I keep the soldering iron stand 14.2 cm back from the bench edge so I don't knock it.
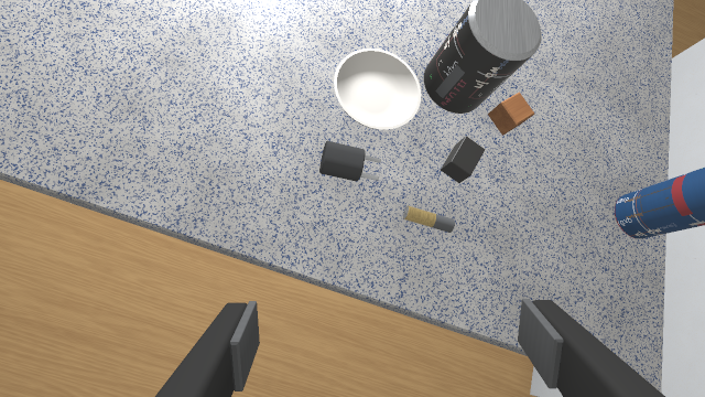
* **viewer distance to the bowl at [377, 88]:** 45.2 cm
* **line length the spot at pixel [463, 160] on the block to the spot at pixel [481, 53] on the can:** 10.4 cm
